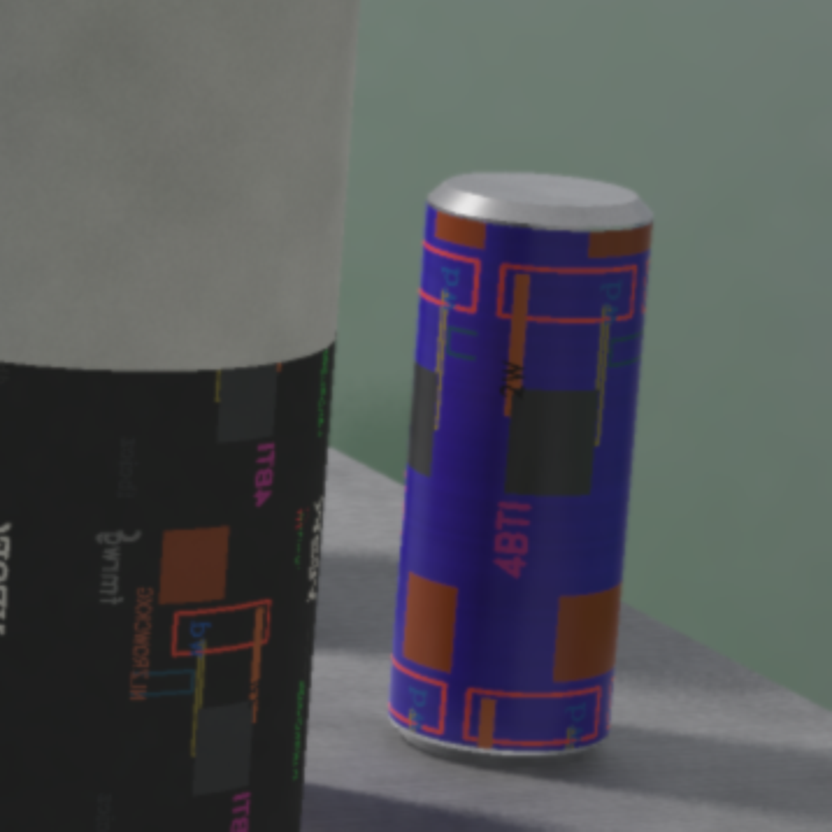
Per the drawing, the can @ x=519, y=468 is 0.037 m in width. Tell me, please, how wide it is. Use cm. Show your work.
True size ≈ 3.7 cm (given)
So the width is 3.7 cm.
